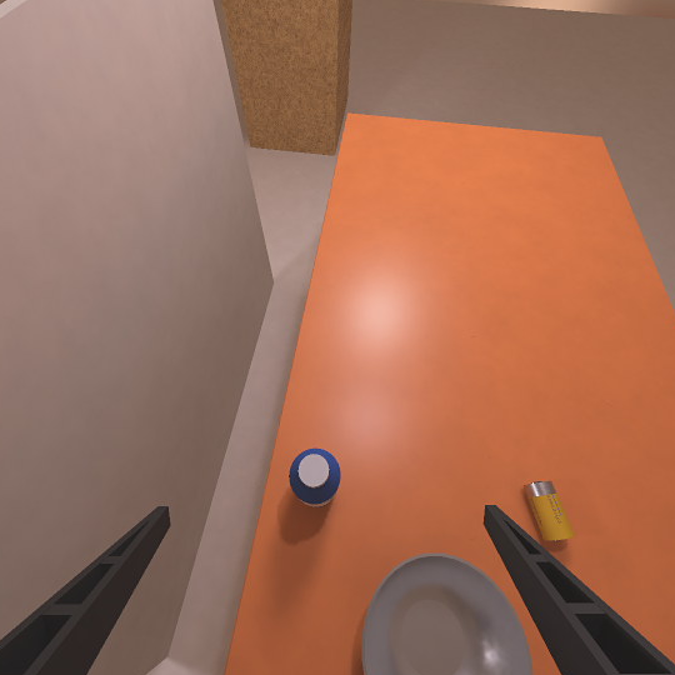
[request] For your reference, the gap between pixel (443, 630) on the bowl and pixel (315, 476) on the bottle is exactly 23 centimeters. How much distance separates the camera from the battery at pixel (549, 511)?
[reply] It's 40.1 centimeters away.
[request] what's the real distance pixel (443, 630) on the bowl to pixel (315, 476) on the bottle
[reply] According to the information above, 23 centimeters.
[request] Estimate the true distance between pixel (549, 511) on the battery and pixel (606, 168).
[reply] 78.6 centimeters
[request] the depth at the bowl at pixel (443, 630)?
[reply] It's 36.6 centimeters away.
